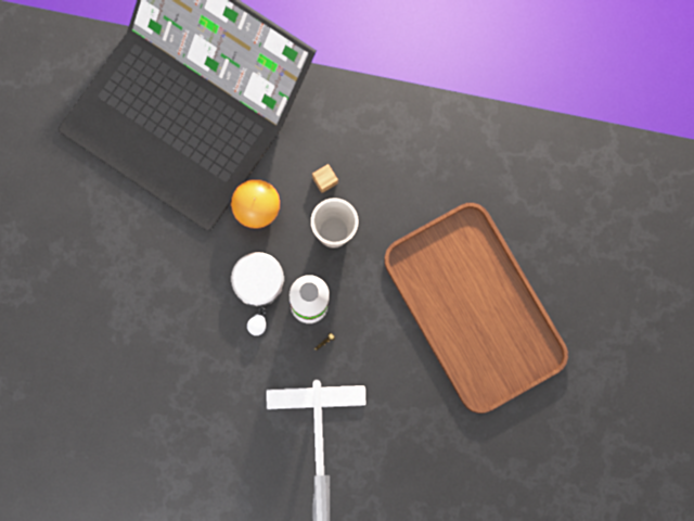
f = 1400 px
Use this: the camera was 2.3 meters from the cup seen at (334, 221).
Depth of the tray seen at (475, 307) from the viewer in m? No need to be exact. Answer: 2.3
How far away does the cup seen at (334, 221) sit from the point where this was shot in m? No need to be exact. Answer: 2.3
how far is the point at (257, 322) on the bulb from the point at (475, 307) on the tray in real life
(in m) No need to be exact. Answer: 0.4
